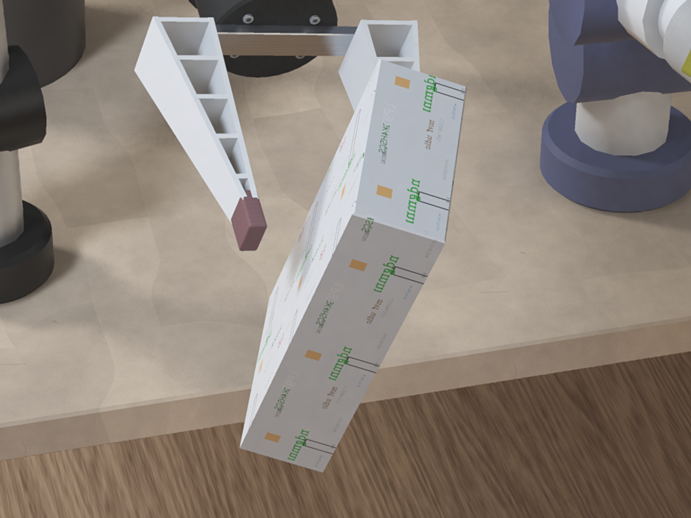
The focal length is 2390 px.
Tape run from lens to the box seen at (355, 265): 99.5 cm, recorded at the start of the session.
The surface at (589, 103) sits 165.9 cm from the camera.
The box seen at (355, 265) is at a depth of 99.5 cm.
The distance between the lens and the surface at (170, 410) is 150.4 cm.
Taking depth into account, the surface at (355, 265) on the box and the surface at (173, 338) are 56.8 cm apart.
